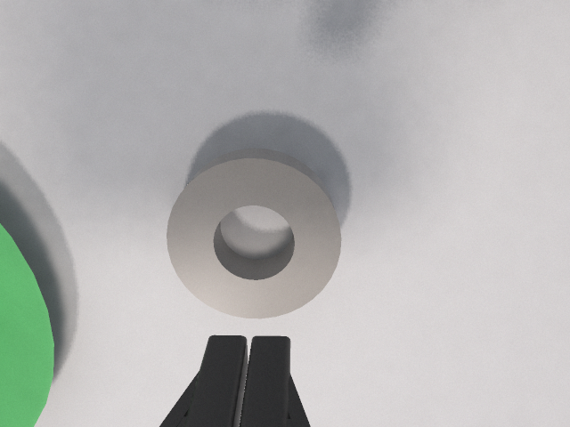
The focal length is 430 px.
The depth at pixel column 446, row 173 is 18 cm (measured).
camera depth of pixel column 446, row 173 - 18 cm
